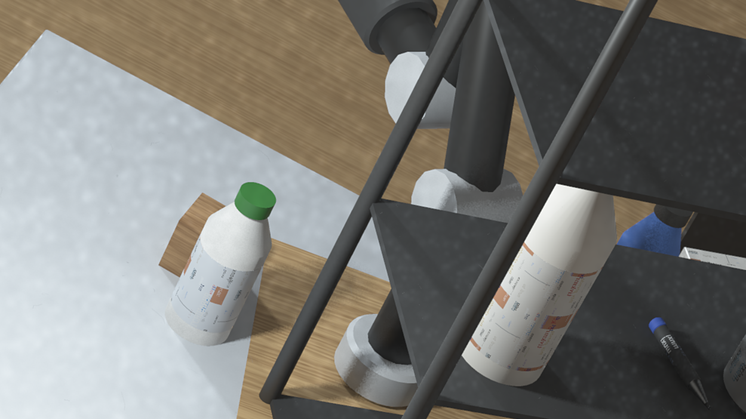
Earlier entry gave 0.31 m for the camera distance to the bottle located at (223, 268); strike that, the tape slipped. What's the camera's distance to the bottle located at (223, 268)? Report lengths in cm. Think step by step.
Actual size ≈ 5.4 cm
Endpoints: (194, 247), (256, 278)
Size in the image = √((256 - 194)² + (278 - 247)²) = 69 px
Focal length ≈ 3150 px
Distance from the camera = focal length × actual size / size in the image = 3150 × 5.4 / 69 = 246.5 cm
